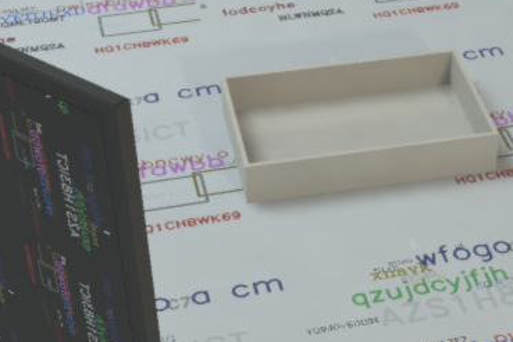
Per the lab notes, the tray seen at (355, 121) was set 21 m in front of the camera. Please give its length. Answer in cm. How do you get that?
21 m can't be right, so I'll go by the picture.
Depth ≈ 124.9 cm
Opposite edges: (231, 140), (484, 106)
Size in the image = √((484 - 231)² + (140 - 106)²) = 255 px
Focal length ≈ 1360 px
True size = depth · size in the image / focal length = 124.9 · 255 / 1360 = 23.4 cm
